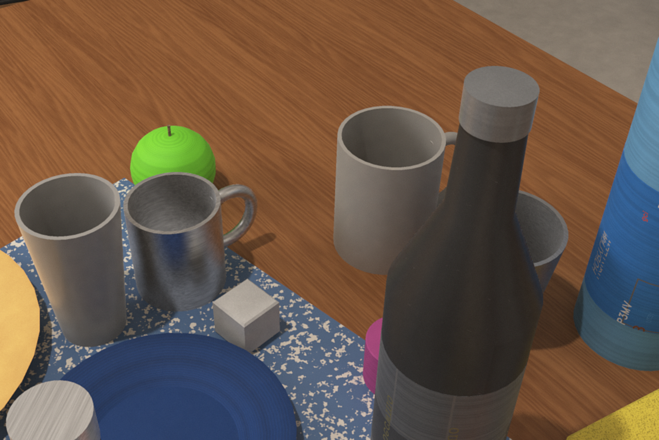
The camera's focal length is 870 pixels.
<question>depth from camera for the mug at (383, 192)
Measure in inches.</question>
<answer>Around 25.1 in</answer>
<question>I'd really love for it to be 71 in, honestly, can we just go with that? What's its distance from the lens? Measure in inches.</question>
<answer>Around 25.1 in</answer>
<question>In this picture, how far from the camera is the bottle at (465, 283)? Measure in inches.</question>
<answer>Around 15.2 in</answer>
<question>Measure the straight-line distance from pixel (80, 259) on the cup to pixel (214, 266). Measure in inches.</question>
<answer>Around 4.5 in</answer>
